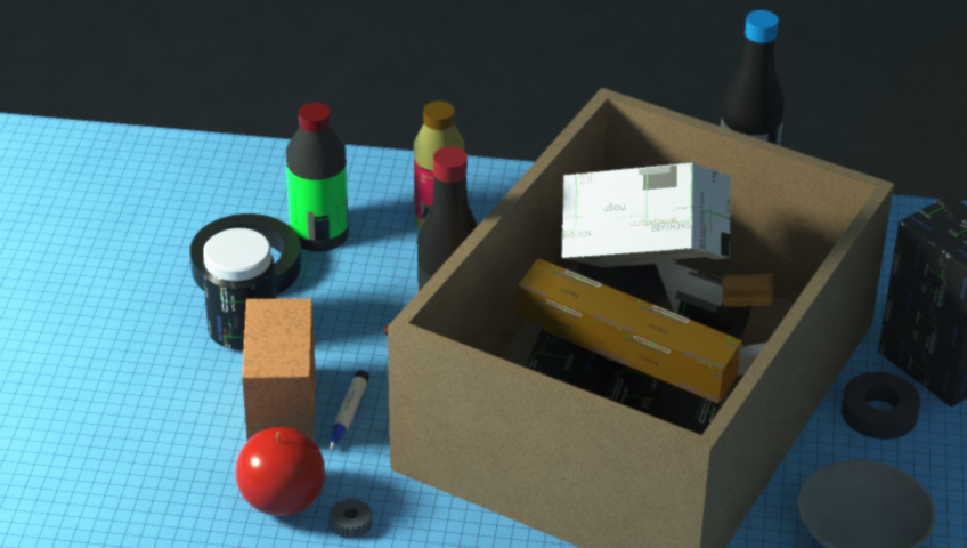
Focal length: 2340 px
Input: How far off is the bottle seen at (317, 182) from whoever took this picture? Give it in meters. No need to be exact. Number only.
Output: 2.3
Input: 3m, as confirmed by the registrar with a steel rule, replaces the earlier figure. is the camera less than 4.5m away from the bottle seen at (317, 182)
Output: yes
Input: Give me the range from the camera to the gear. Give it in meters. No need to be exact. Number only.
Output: 2.7
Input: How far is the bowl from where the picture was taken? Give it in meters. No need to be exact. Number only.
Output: 2.7
